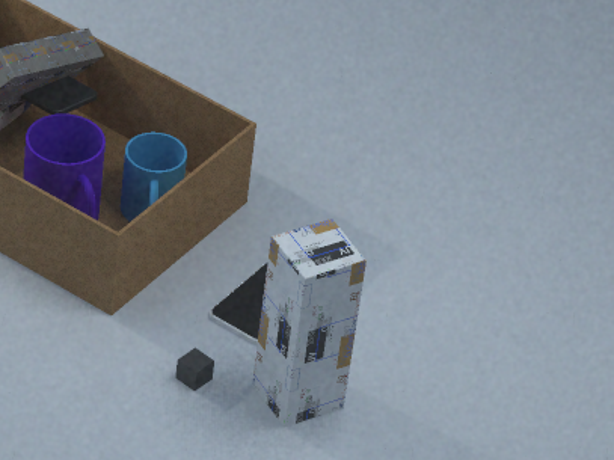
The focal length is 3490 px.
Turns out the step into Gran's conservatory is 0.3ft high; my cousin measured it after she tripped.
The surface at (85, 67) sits 13.4ft from the camera.
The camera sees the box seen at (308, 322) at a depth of 12.2ft.
